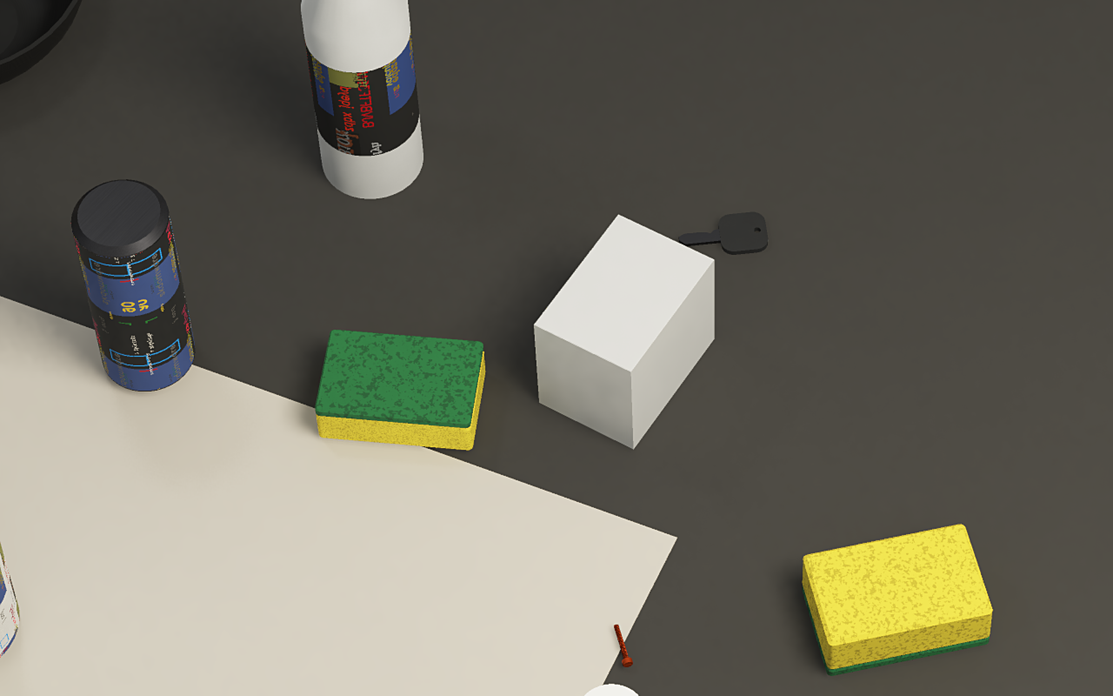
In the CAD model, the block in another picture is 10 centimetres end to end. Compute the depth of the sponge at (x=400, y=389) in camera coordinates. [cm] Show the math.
Physical size ≈ 9.0 cm
Endpoints: (320, 382), (481, 396)
Size in the image = sqrt((481 - 320)^2 + (396 - 382)^2) = 162 px
Focal length ≈ 3750 px
Depth = focal length * physical size / size in the image = 3750 * 9.0 / 162 = 208.3 cm
